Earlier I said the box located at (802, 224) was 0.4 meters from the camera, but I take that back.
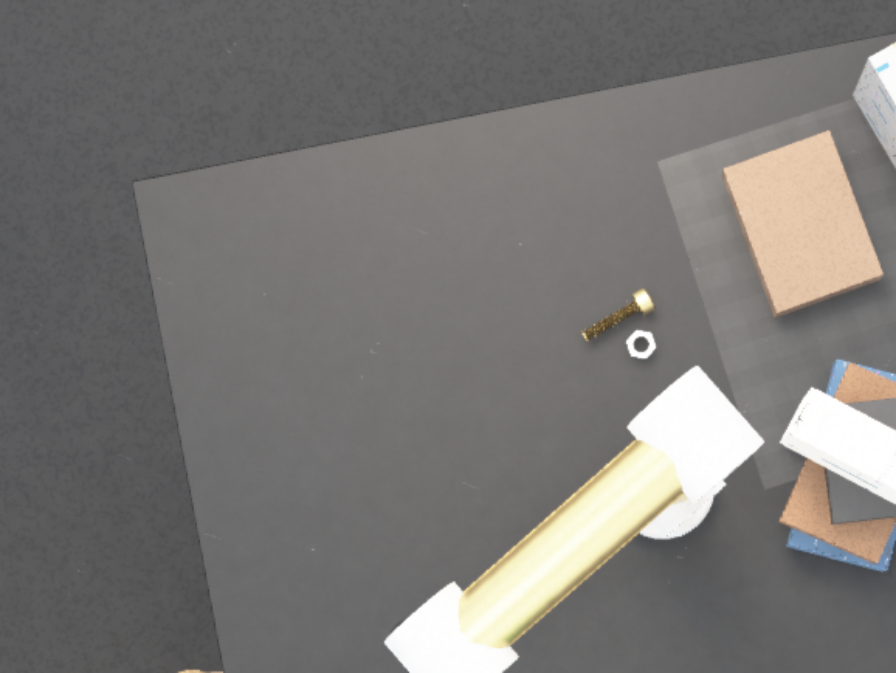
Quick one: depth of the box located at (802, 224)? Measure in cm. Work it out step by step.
Actual span ≈ 14.2 cm
Endpoints: (747, 244), (856, 203)
Span in pixels = sqrt((856 - 747)^2 + (244 - 203)^2) = 116 px
Focal length ≈ 2700 px
Depth = focal length * actual span / span in pixels = 2700 * 14.2 / 116 = 330.5 cm
